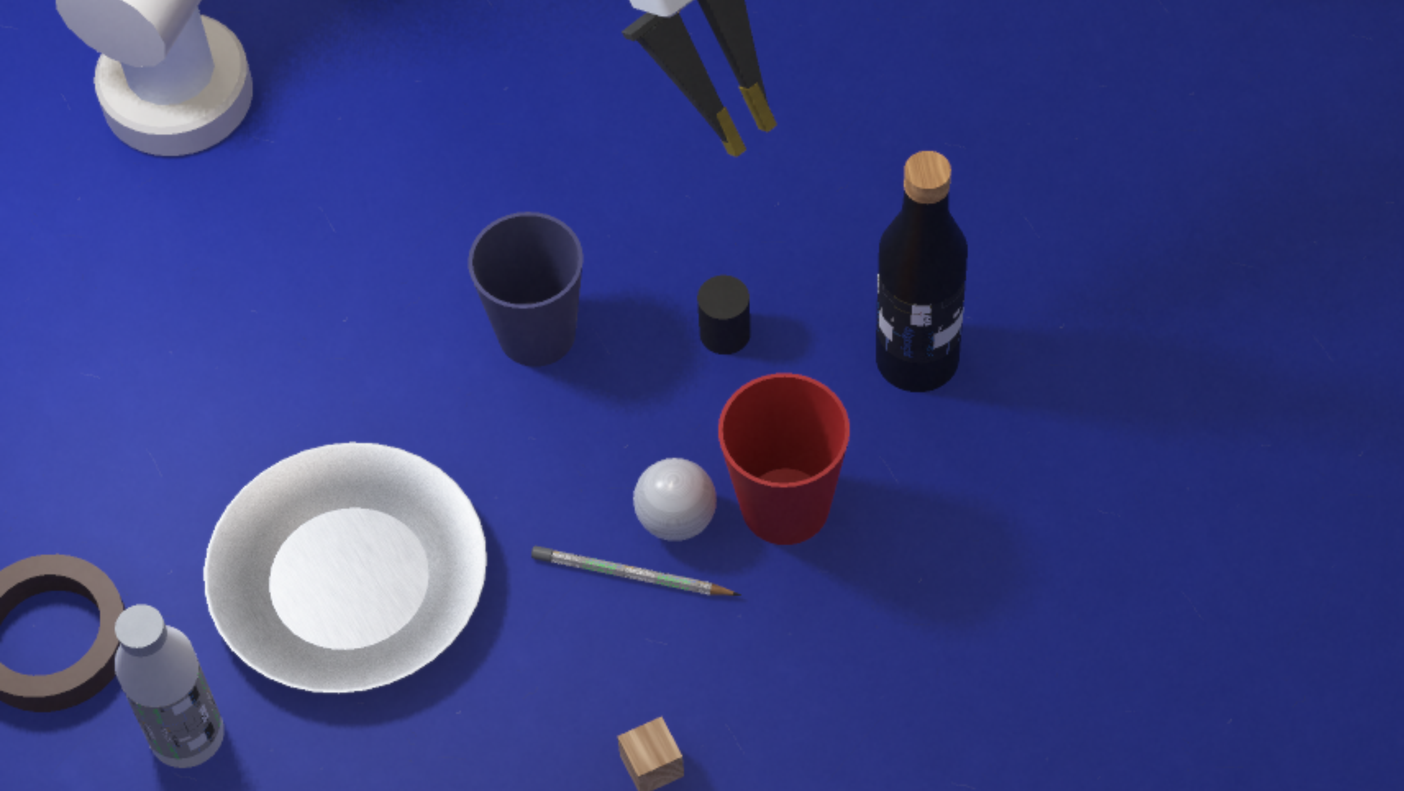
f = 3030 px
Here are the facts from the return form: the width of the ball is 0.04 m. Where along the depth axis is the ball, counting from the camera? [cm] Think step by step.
Actual size ≈ 4.0 cm (given)
Endpoints: (646, 528), (703, 471)
Size in the image = √((703 - 646)² + (528 - 471)²) = 81 px
Distance = focal length × actual size / size in the image = 3030 × 4.0 / 81 = 149.6 cm
